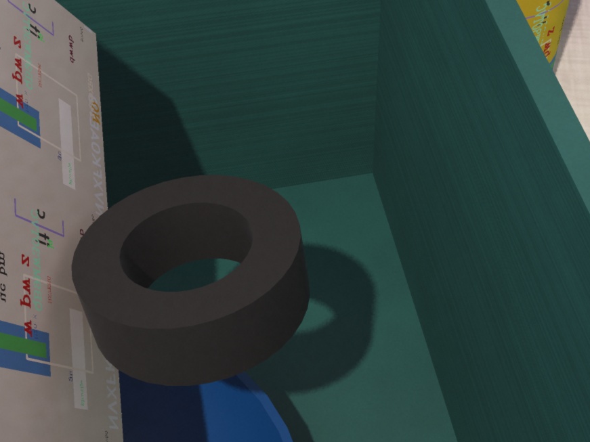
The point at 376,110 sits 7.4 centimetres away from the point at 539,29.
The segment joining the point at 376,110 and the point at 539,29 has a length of 7.4 centimetres.
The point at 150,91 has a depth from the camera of 35.4 centimetres.
